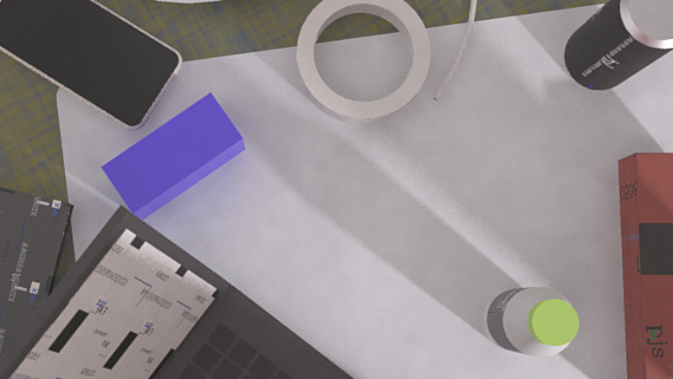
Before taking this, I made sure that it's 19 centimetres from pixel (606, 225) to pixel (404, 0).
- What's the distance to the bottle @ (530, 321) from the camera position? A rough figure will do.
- 52 centimetres
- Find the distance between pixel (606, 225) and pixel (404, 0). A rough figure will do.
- 19 centimetres
